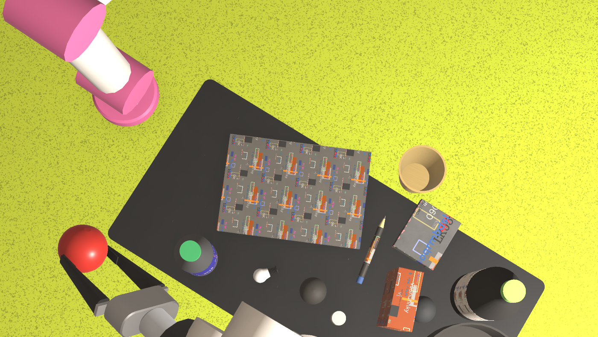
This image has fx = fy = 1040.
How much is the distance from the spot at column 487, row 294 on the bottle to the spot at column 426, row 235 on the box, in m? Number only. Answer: 0.23
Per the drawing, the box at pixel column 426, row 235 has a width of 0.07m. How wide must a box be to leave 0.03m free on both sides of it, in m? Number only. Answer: 0.13
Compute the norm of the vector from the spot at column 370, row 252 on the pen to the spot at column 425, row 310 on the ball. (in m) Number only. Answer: 0.12
